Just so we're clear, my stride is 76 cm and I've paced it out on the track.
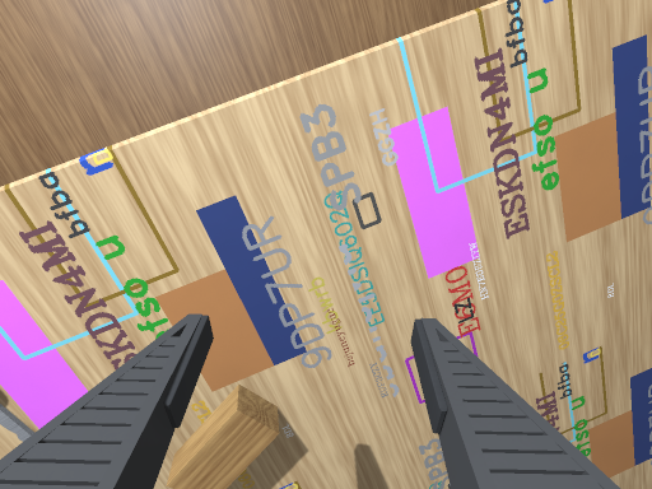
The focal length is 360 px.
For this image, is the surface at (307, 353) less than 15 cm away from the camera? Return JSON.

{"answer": false}

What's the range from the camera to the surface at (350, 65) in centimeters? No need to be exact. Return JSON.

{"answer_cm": 17}

